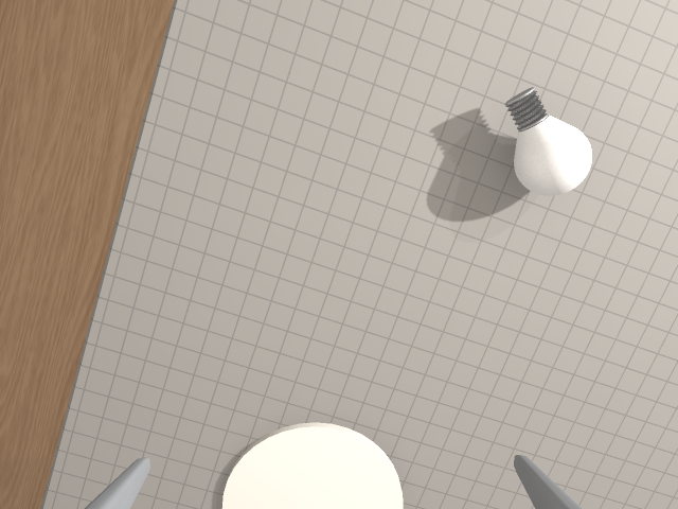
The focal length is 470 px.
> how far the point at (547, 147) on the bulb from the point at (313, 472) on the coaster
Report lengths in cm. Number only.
20
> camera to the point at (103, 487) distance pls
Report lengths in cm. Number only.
25
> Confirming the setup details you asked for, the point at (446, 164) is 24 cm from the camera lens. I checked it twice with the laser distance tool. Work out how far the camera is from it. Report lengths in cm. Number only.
24
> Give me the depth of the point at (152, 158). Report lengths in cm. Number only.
23
